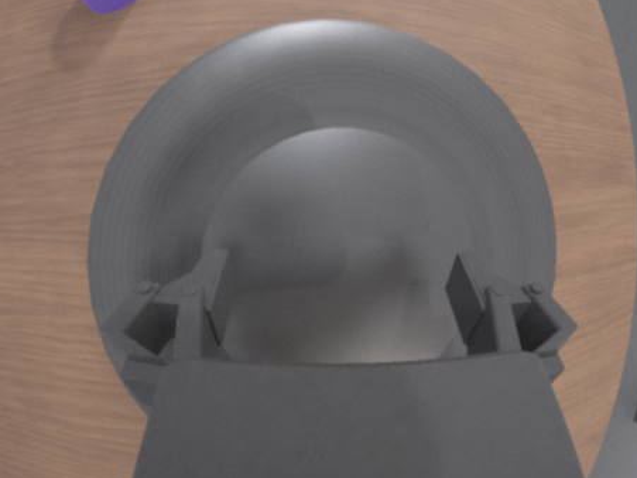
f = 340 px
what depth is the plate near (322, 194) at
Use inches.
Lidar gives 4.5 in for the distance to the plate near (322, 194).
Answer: 4.5
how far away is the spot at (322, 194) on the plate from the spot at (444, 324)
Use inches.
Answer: 2.7
